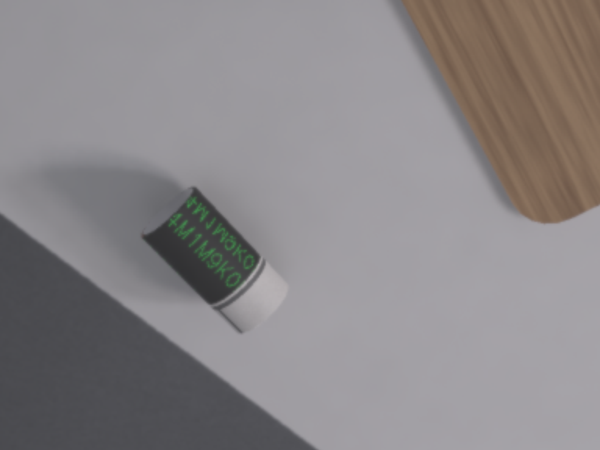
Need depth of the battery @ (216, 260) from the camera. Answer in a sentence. The battery @ (216, 260) sits about 12 inches away.
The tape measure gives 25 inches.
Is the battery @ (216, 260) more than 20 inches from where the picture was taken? yep
